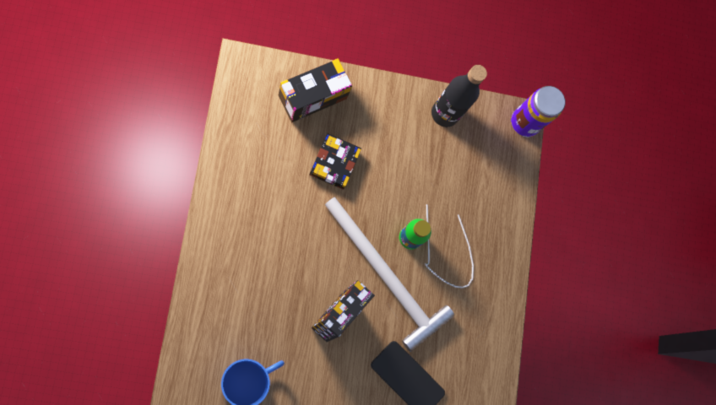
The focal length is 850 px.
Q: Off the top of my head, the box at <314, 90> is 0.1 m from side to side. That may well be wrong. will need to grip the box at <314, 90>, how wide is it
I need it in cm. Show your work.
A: Depth ~ 164.7 cm
Opposite edges: (306, 72), (322, 109)
Size in the image = sqrt((322 - 306)**2 + (109 - 72)**2) = 40 px
Physical size = depth * size in the image / focal length = 164.7 * 40 / 850 = 7.8 cm
